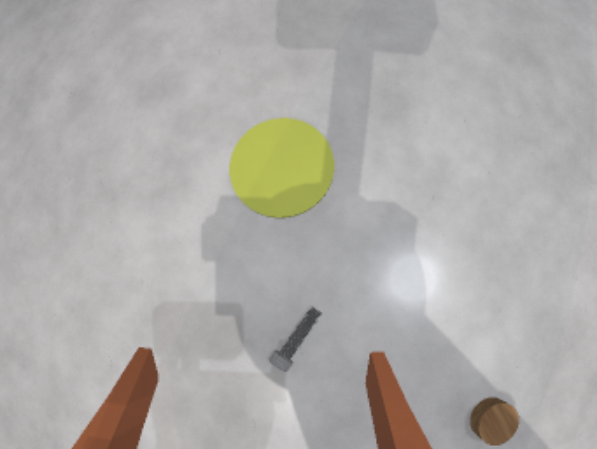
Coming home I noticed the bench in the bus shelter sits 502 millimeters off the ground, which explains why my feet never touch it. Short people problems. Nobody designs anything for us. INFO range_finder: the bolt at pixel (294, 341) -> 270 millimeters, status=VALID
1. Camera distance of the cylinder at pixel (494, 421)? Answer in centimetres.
about 23.9 centimetres
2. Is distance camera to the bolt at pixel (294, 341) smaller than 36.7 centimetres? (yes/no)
yes
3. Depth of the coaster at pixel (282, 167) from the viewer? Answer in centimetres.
about 30.2 centimetres
